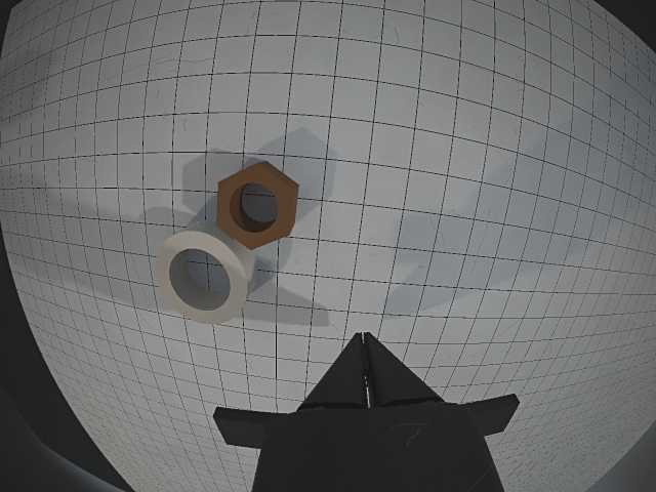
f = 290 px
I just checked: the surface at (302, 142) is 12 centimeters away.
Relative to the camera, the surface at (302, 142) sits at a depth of 12 centimeters.
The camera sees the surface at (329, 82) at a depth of 11.1 centimeters.
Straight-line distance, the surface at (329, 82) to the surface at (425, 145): 5 centimeters.
